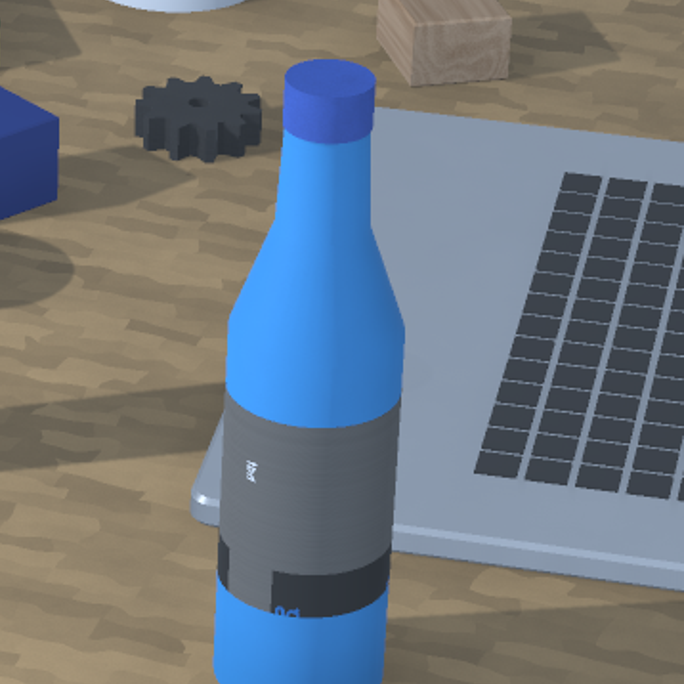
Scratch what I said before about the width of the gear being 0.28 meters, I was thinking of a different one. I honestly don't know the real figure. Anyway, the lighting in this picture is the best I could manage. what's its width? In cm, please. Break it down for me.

Distance ≈ 196.8 cm
Endpoints: (136, 119), (260, 119)
Size in the image = 260 - 136 = 124 px
Focal length ≈ 4520 px
Actual size = distance × size in the image / focal length = 196.8 × 124 / 4520 = 5.4 cm
